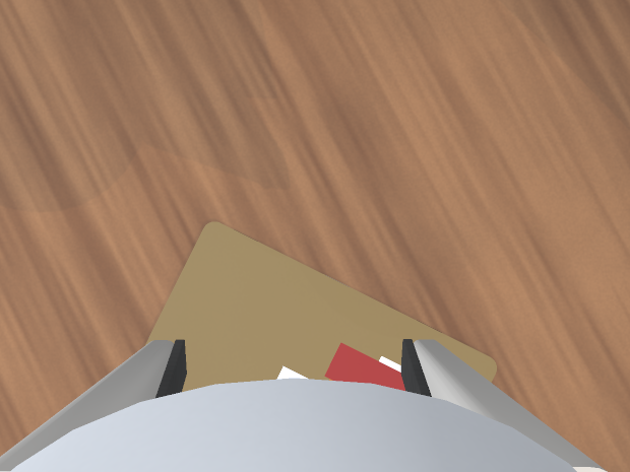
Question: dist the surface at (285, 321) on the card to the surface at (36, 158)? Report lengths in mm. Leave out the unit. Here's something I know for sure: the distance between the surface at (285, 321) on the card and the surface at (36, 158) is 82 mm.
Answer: 82

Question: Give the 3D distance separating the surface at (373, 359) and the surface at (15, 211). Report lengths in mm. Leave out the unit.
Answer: 106

